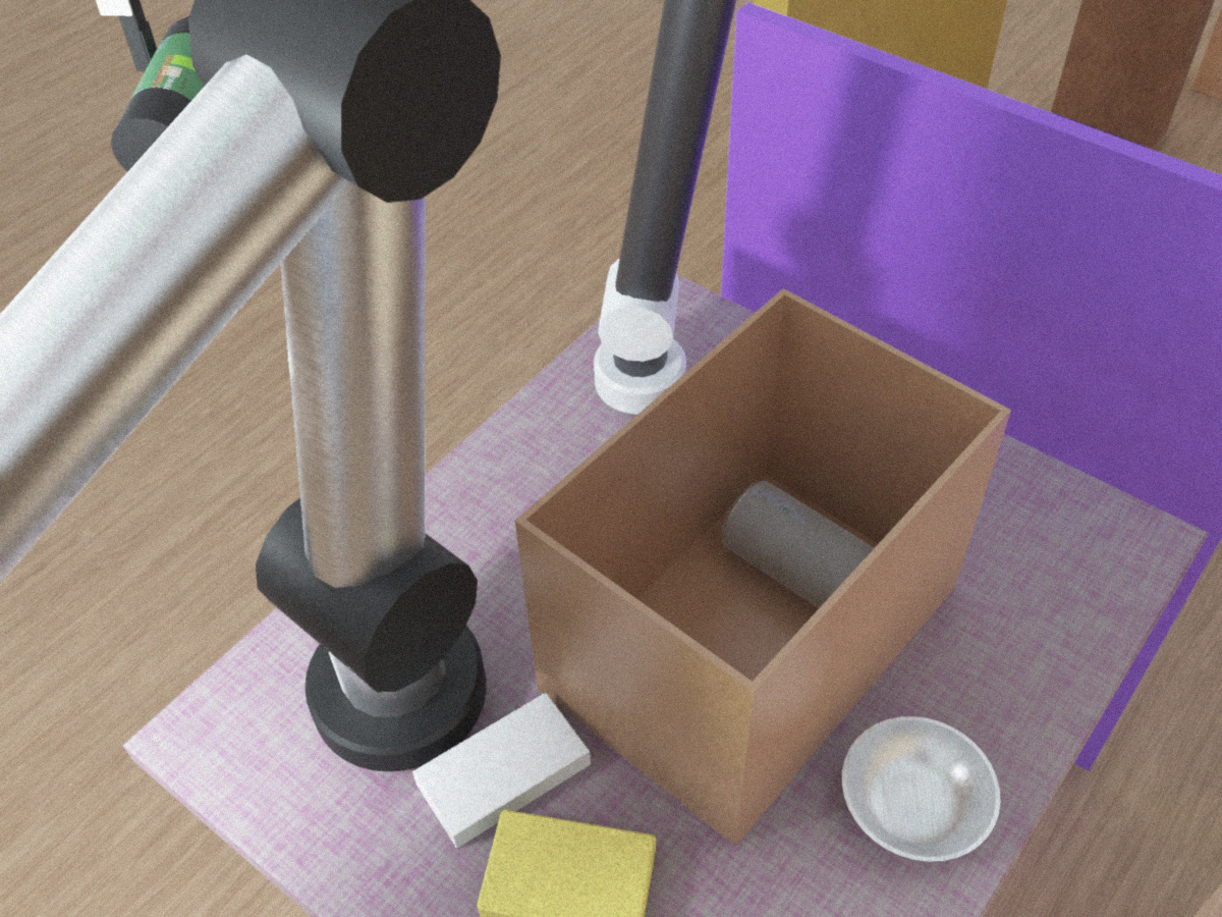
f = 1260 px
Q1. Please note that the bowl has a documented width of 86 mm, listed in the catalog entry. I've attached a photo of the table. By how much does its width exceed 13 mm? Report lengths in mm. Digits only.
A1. 73

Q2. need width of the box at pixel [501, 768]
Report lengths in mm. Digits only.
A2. 50

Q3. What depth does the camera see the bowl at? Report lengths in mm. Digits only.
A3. 726

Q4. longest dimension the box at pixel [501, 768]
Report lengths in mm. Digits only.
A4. 91

